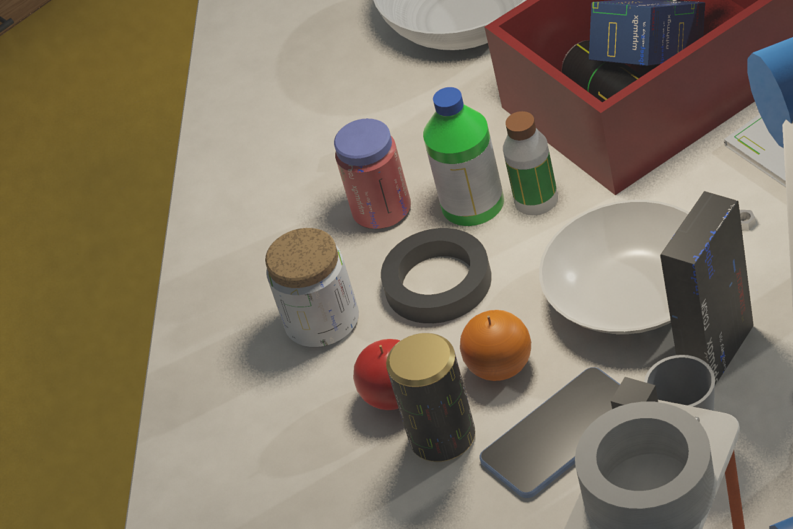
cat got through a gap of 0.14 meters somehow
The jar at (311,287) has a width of 0.08 meters.
